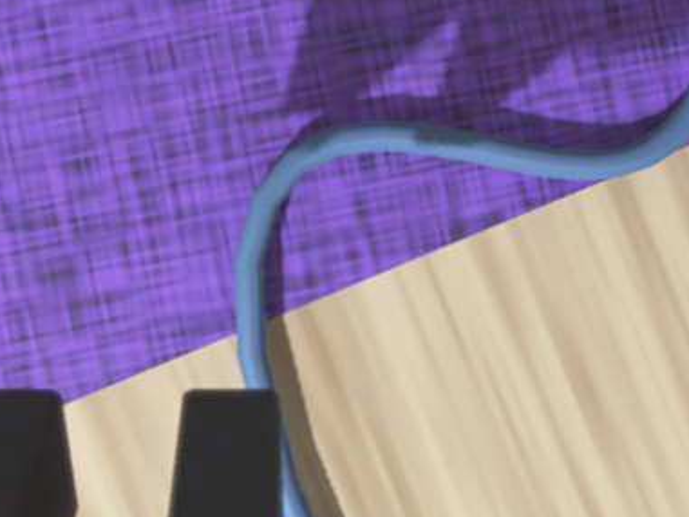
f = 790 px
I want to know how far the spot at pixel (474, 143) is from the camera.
0.156 m
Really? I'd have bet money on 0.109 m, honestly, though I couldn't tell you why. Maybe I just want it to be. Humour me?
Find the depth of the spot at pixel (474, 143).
0.156 m
